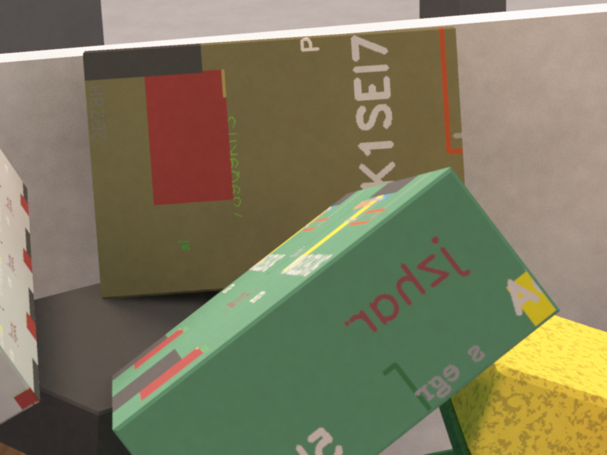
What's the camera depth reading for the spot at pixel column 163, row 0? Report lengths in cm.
399.6cm
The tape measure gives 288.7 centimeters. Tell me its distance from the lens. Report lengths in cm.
288.7cm
